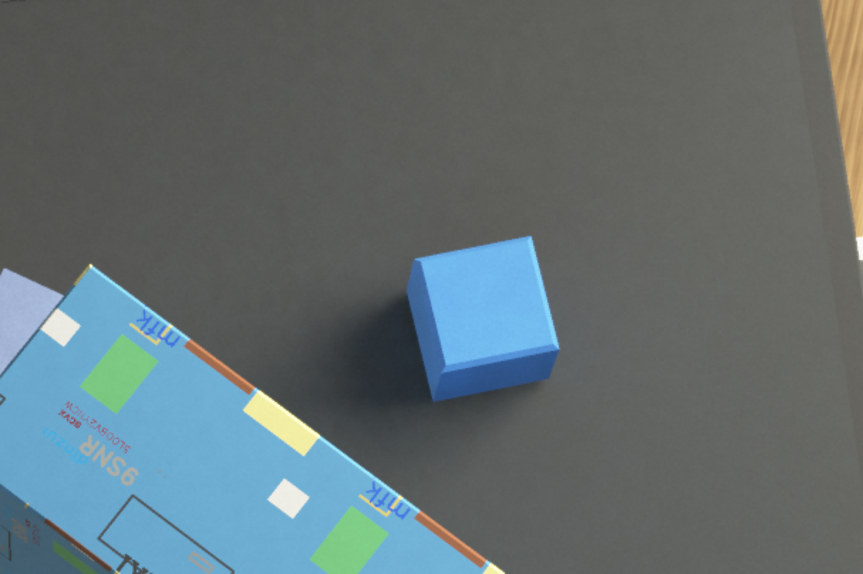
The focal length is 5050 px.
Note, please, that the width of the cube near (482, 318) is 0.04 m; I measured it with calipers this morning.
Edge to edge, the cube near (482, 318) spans 0.04 m.
